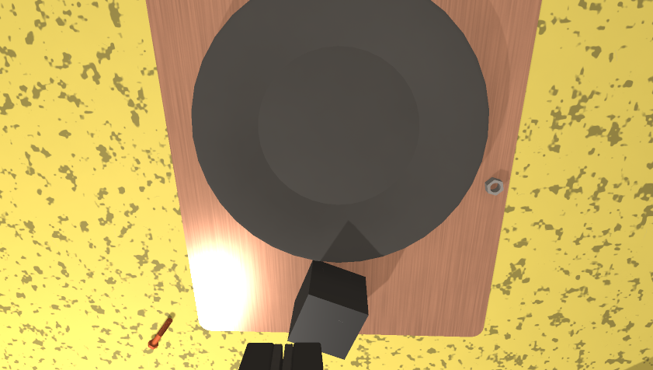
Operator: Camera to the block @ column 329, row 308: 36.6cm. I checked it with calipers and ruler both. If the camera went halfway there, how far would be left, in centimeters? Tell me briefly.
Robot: That would be 18.3cm.
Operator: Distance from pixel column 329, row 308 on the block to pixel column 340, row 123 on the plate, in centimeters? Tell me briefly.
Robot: It comes to 17.3cm.
